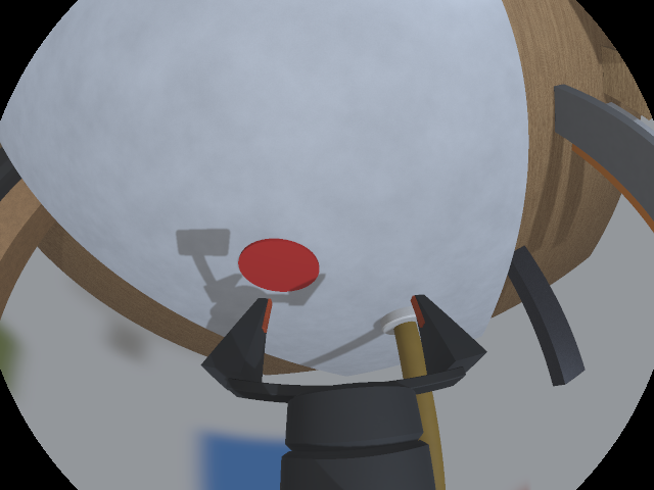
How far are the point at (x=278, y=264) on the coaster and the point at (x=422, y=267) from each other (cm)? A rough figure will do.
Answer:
19 centimeters
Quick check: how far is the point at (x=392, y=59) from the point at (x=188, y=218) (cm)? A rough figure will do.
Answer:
23 centimeters
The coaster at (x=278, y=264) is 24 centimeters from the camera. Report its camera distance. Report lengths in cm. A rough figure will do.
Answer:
24 centimeters
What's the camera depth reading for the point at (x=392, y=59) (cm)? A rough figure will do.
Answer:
10 centimeters
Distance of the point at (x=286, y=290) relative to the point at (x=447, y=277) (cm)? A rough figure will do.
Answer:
23 centimeters
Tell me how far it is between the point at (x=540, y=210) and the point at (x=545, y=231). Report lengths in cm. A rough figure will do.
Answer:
49 centimeters
